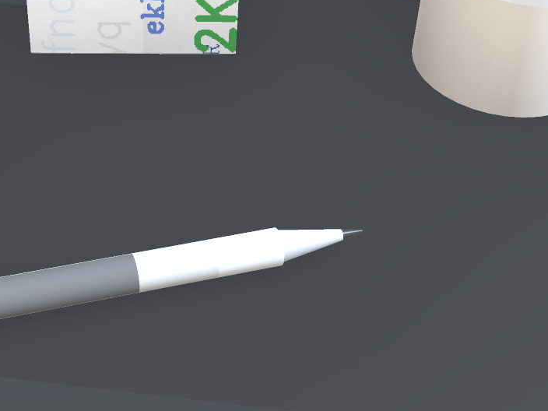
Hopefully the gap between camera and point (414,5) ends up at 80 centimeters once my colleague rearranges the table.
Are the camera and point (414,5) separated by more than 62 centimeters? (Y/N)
N
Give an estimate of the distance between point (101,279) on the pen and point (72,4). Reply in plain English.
~10.9 centimeters
